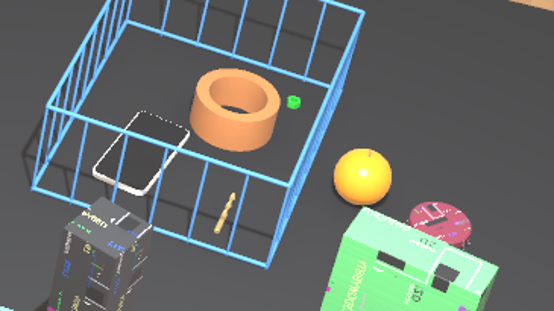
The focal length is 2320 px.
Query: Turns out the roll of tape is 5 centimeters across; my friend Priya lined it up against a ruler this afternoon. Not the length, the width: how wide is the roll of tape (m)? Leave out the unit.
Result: 0.05
